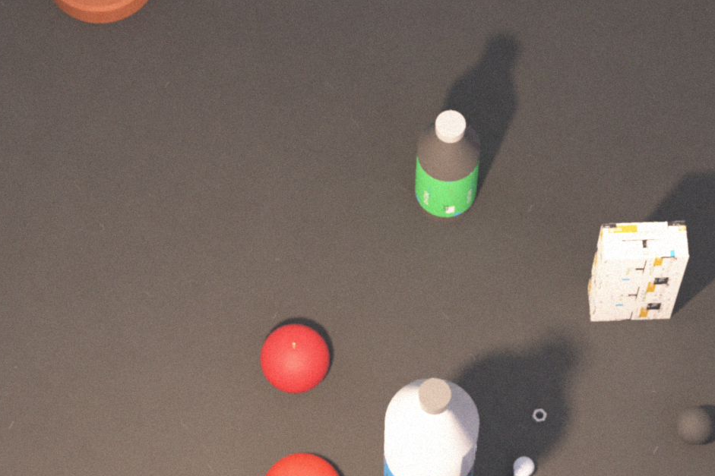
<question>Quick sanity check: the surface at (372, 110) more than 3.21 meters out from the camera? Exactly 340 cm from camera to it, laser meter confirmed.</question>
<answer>Yes</answer>
